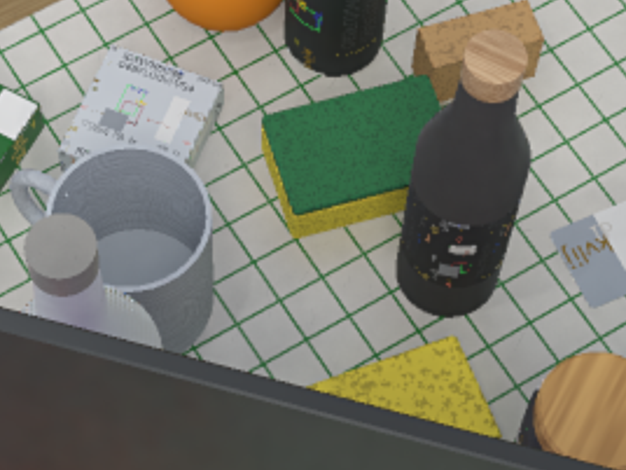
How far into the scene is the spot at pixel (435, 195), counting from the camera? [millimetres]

993 mm

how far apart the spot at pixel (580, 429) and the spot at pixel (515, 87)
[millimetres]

165 mm

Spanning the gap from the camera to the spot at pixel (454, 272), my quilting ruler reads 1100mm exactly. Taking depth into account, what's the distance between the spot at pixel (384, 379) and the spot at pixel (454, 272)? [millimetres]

74 mm

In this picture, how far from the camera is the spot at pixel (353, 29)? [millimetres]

1176 mm

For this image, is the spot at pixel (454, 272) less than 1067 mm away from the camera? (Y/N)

N

